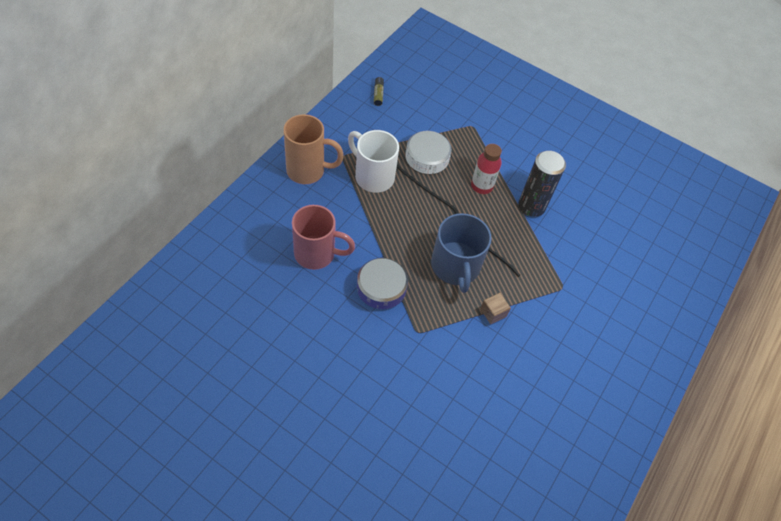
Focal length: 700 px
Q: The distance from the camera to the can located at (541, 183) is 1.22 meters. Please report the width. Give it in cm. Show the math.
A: Distance = 122.0 cm (from the question)
Edge pixels: (527, 178), (554, 189)
Size in pixels = sqrt((554 - 527)^2 + (189 - 178)^2) = 29 px
Actual size = distance * size in pixels / focal length = 122.0 * 29 / 700 = 5.1 cm
